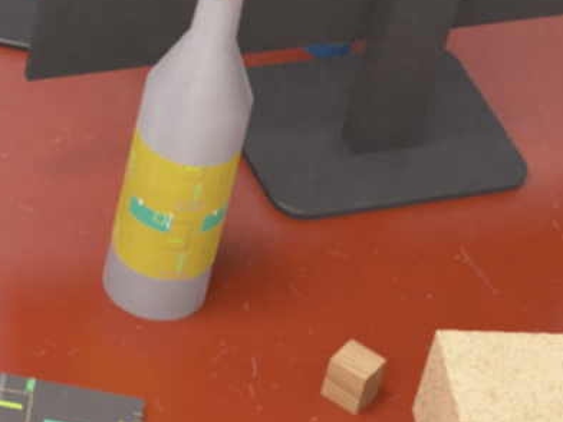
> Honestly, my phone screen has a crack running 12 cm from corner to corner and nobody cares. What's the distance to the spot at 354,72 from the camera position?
The spot at 354,72 sits about 299 cm away.
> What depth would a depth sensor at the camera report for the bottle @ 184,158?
Somewhere near 264 cm.
